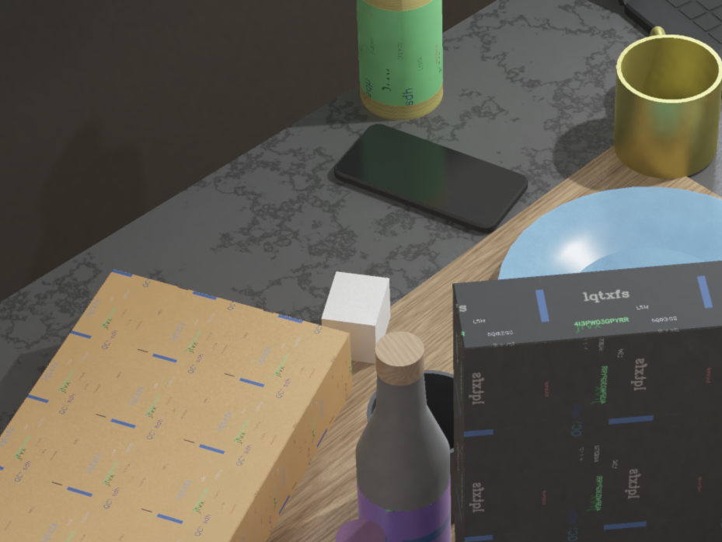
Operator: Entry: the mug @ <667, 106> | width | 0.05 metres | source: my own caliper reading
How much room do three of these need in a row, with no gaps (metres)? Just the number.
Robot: 0.15
